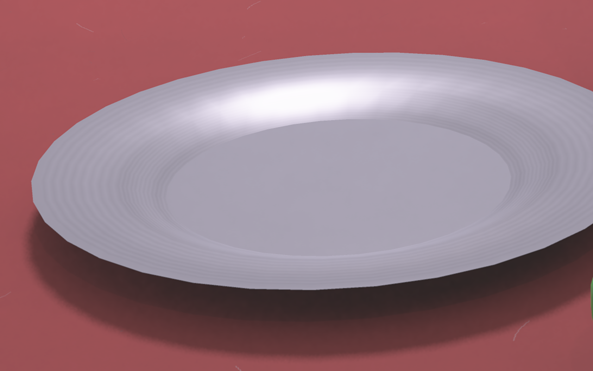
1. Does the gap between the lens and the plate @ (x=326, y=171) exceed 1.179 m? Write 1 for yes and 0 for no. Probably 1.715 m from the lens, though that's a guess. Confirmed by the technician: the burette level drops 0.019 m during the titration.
0.
